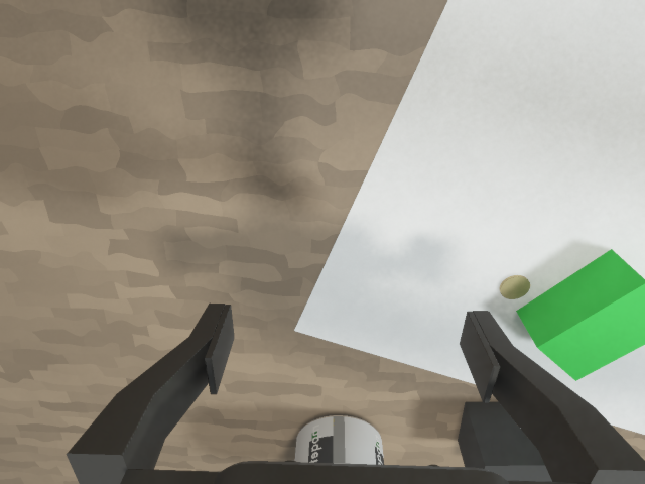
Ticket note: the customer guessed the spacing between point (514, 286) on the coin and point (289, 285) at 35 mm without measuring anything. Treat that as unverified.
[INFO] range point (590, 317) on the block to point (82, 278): 318 mm.
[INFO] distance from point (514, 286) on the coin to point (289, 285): 146 mm.
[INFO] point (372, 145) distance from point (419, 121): 27 mm.
